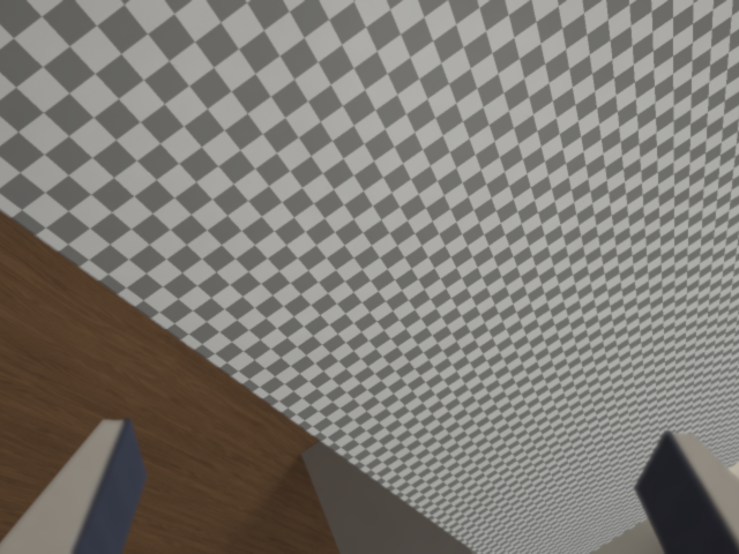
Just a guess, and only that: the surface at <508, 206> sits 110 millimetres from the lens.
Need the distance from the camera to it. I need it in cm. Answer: 42.1cm
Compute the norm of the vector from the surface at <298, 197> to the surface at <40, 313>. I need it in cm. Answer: 124.1cm
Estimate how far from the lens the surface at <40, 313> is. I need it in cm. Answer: 131.7cm
